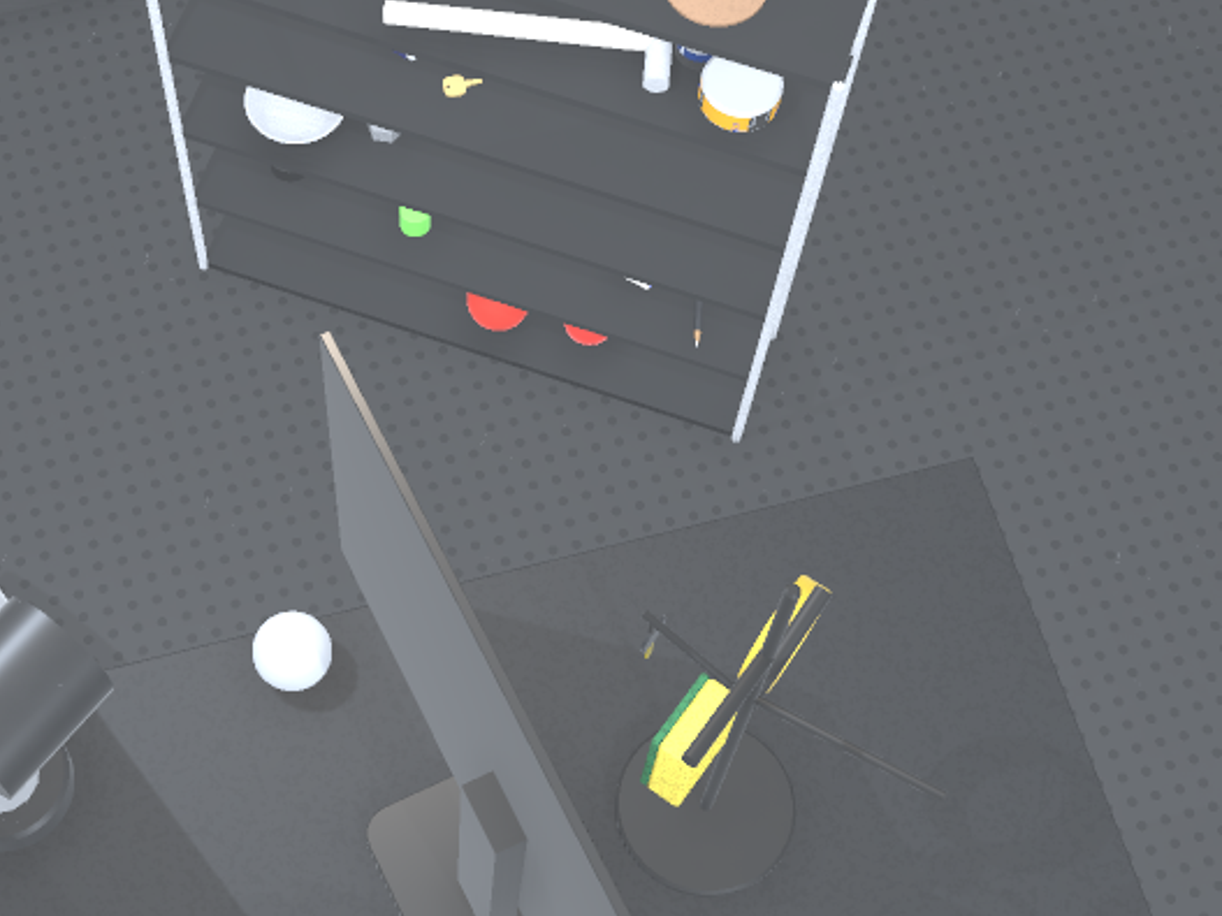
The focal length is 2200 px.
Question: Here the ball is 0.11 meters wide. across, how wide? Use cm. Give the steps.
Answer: Physical size ≈ 11.0 cm (as stated)
Answer: 11.0 cm
